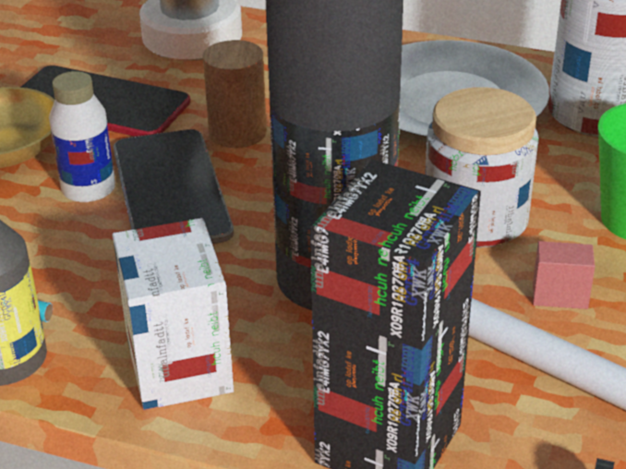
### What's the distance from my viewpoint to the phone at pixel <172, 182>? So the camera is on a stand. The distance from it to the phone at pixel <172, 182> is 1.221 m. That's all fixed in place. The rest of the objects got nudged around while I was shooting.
1.221 m.

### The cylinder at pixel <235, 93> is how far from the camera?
1.248 m.

